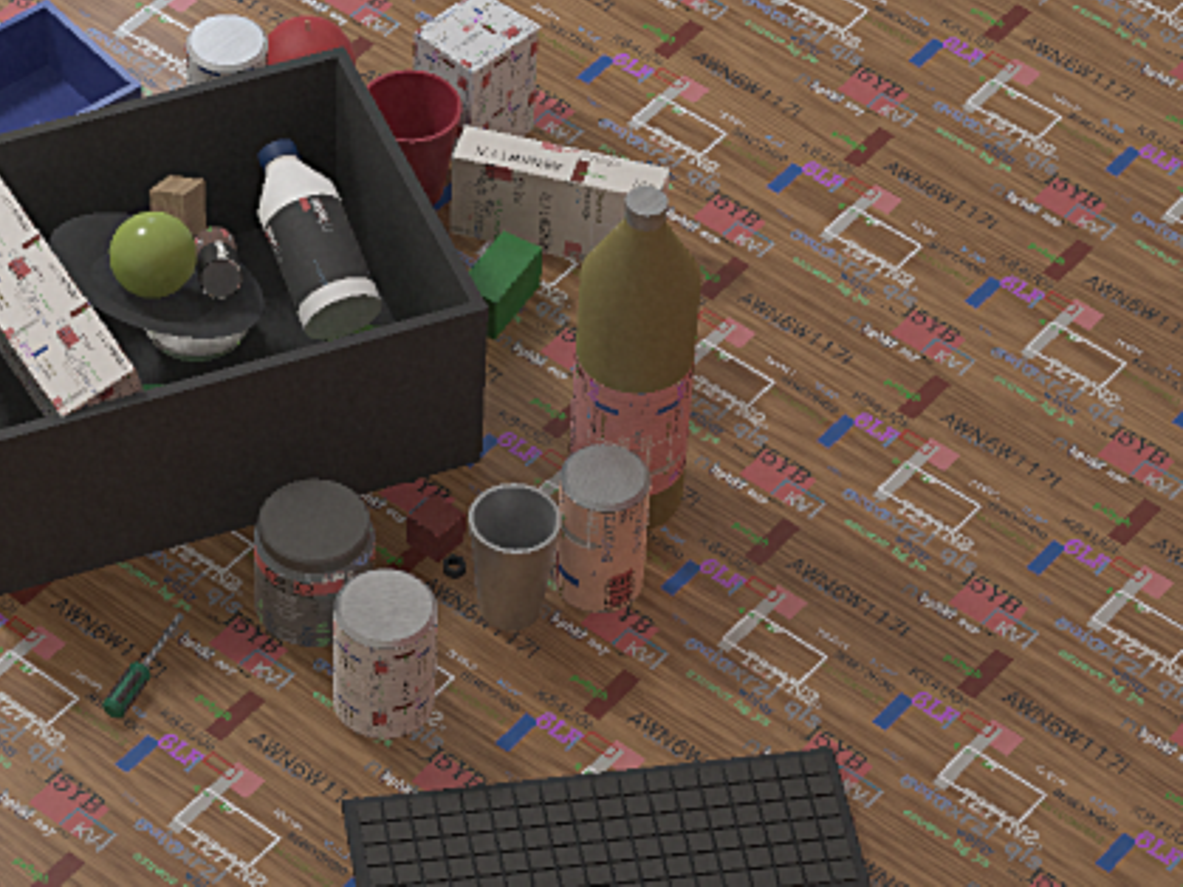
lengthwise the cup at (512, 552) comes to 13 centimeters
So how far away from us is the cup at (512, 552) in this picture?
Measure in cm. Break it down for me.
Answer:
Real size ≈ 13.0 cm (your figure)
Edges: (515, 484), (515, 628)
Apparent size = 628 − 484 = 144 px
Focal length ≈ 4920 px
Depth = focal length × real size / apparent size = 4920 × 13.0 / 144 = 444.2 cm
